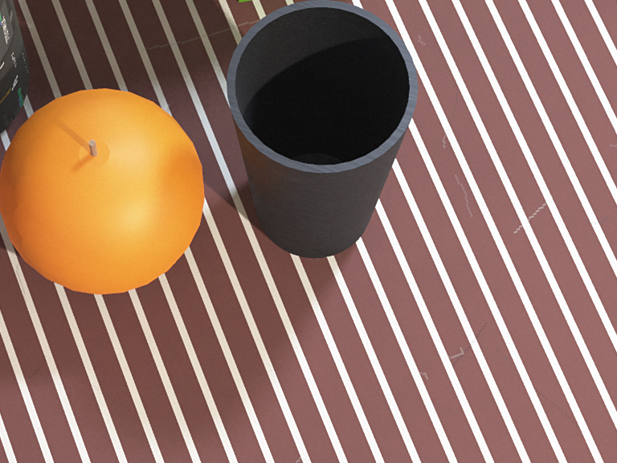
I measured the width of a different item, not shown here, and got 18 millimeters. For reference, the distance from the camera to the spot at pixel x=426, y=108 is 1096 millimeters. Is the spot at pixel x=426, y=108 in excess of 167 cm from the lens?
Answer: No
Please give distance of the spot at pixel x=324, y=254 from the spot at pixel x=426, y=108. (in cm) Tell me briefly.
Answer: I get 10.9 cm.
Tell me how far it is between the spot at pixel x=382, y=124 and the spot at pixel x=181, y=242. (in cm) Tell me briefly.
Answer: 12.1 cm
